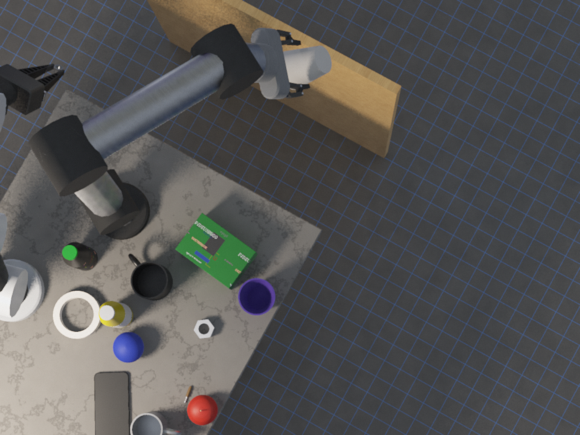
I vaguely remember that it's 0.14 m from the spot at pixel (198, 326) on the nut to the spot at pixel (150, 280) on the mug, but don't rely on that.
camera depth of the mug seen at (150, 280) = 2.83 m
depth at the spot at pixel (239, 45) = 2.33 m
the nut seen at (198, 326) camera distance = 2.8 m
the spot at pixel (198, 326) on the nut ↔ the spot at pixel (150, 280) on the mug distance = 0.15 m
